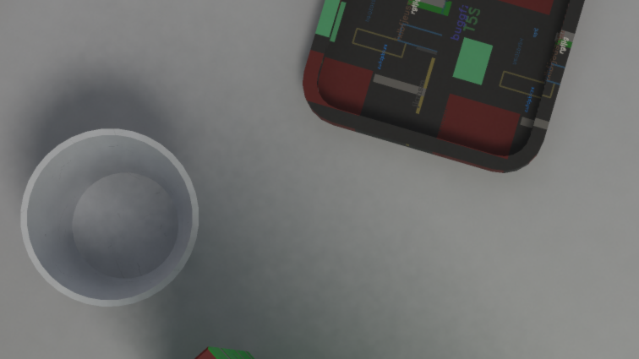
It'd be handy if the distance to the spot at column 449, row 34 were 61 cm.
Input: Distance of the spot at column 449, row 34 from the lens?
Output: about 137 cm
